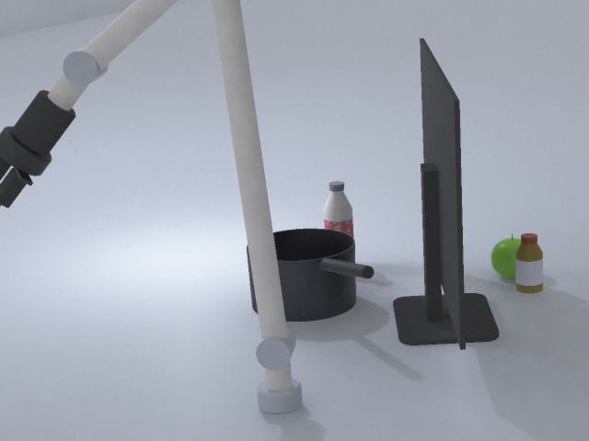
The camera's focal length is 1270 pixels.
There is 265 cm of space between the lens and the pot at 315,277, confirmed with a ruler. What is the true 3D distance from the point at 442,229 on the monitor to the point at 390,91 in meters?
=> 2.65
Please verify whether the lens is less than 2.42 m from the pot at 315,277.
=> No
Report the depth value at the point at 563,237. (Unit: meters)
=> 3.13
